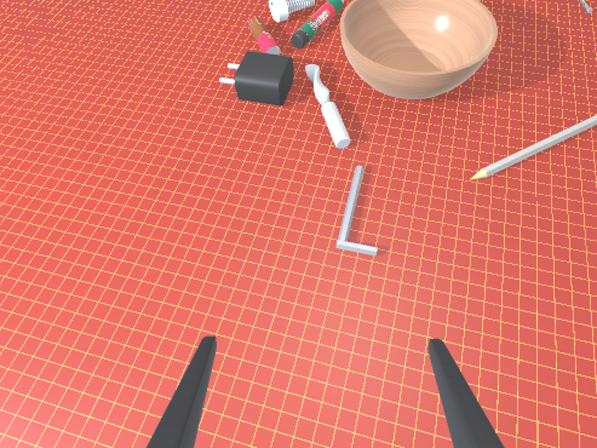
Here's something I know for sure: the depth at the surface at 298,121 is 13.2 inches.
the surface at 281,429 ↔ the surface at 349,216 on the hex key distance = 5.4 inches
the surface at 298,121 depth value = 13.2 inches
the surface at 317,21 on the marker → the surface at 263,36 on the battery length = 2.2 inches
